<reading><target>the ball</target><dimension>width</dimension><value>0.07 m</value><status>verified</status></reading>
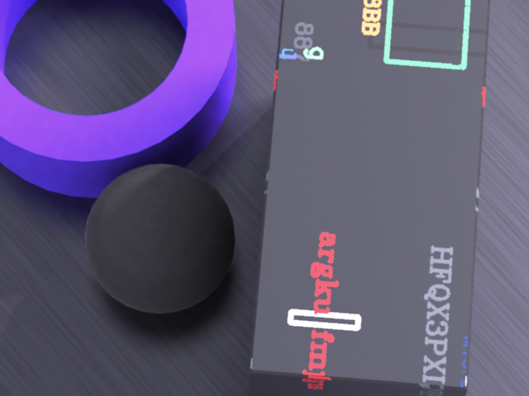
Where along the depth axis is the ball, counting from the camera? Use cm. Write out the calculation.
Actual span = 7.0 cm (your figure)
Endpoints: (89, 262), (231, 214)
Apparent span = √((231 - 89)² + (262 - 214)²) = 150 px
Focal length ≈ 2070 px
Distance from the camera = focal length · actual span / apparent span = 2070 · 7.0 / 150 = 96.6 cm
